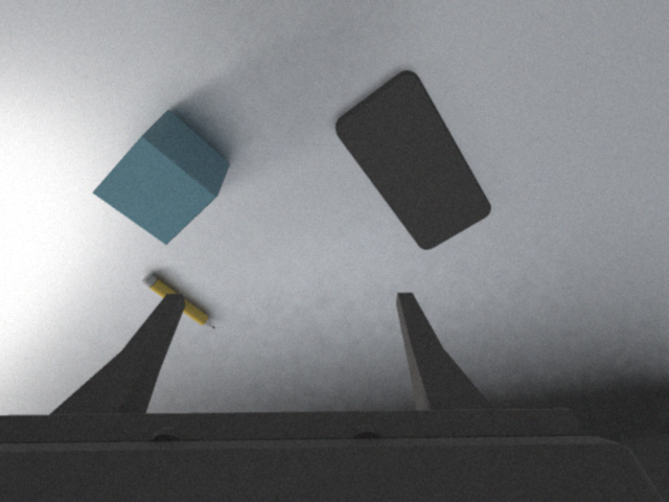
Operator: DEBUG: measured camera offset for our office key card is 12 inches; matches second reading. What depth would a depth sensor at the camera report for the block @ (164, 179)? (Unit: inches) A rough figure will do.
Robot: Approximately 10 inches.
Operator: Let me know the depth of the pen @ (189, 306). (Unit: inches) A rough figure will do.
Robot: Looks like 15 inches.
